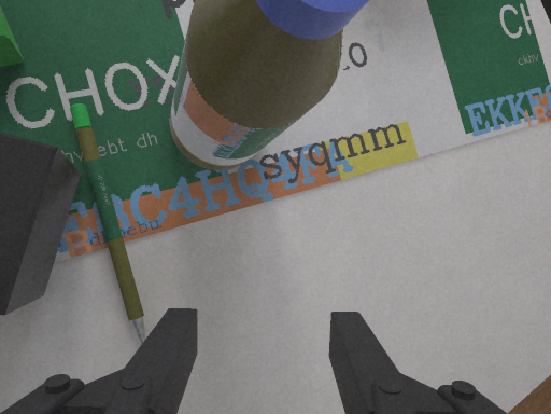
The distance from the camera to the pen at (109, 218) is 200mm.
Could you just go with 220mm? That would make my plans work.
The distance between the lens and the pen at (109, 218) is 200mm.
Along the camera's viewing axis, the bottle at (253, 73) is 118mm out.
